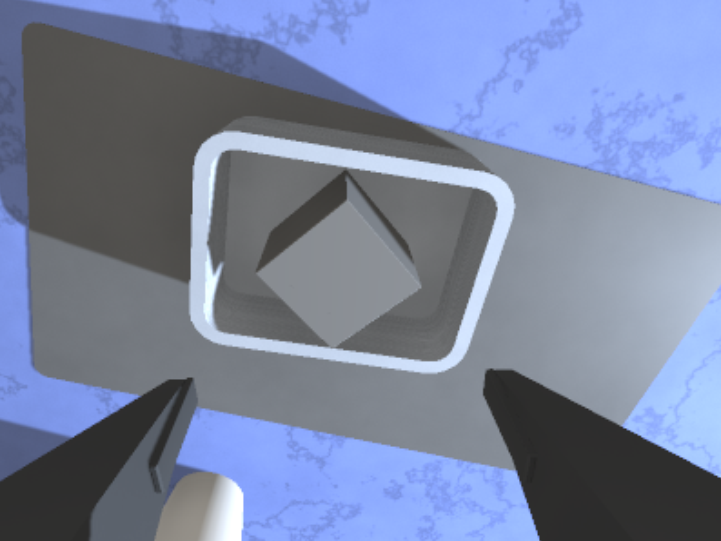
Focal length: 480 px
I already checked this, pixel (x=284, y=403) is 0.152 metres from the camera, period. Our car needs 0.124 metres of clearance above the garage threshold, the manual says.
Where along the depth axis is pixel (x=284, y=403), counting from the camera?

I'll go with the given 0.152 metres.

